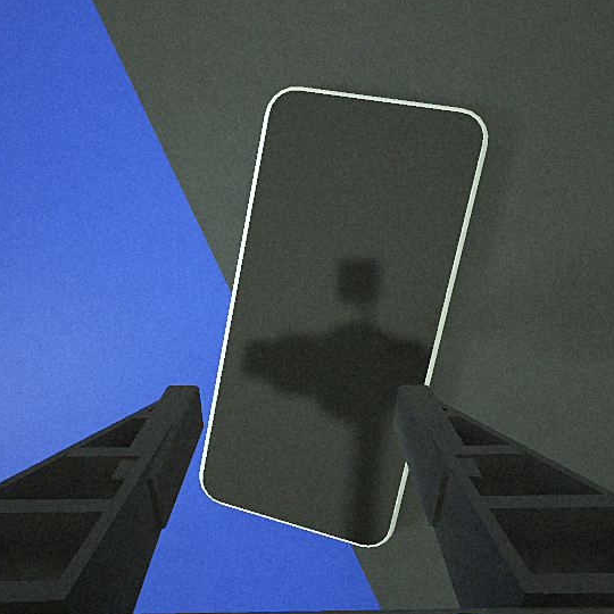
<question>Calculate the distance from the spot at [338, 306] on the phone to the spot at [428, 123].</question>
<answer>~6.5 centimeters</answer>
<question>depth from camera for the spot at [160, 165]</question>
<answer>~13 centimeters</answer>
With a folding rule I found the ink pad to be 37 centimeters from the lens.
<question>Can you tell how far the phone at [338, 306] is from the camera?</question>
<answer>~11.5 centimeters</answer>
